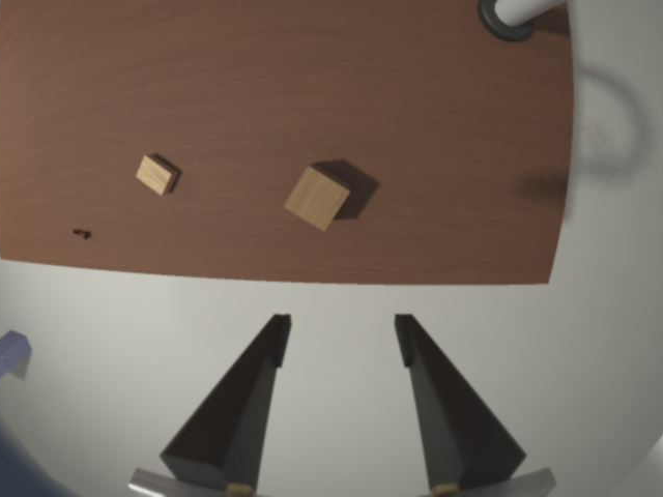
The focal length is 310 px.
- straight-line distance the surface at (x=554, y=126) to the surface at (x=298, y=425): 1610mm.
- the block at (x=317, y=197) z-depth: 370mm.
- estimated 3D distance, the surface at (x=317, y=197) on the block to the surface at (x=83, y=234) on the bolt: 456mm.
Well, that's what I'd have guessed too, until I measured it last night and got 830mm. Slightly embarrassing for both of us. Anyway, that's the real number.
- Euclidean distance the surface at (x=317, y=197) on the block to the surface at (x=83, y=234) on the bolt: 830mm.
